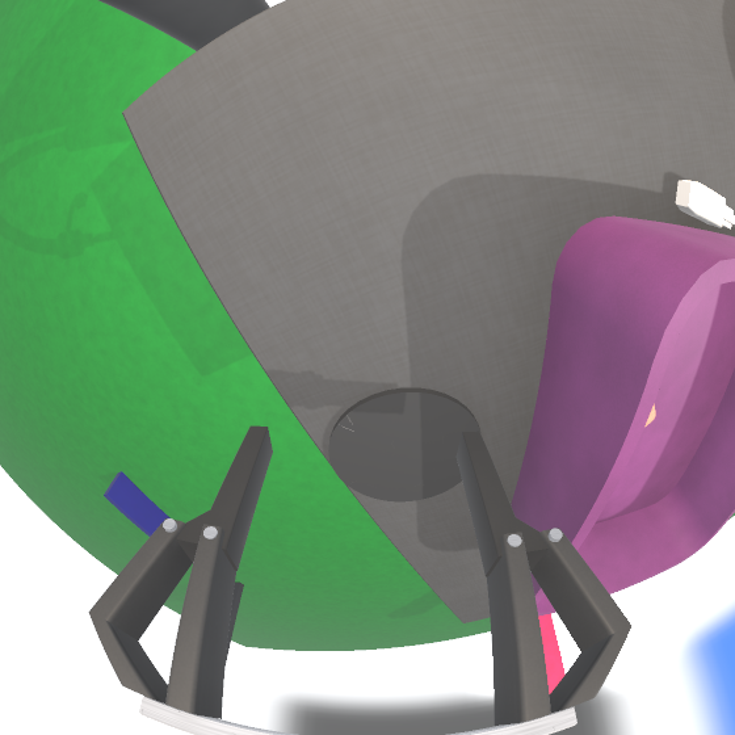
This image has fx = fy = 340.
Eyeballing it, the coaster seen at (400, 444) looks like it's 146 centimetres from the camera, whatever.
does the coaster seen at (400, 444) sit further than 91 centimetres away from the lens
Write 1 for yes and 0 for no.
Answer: 0
